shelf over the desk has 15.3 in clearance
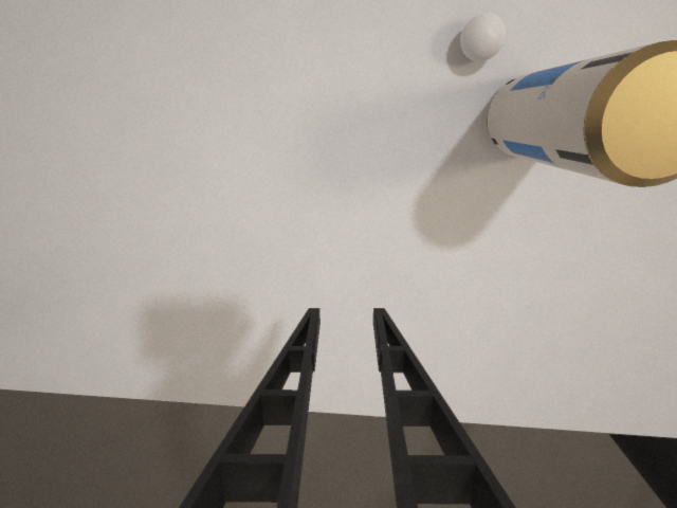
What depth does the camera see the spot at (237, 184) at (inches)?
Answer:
11.9 in.
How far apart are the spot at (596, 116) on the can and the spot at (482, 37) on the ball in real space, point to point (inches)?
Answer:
4.6 in.
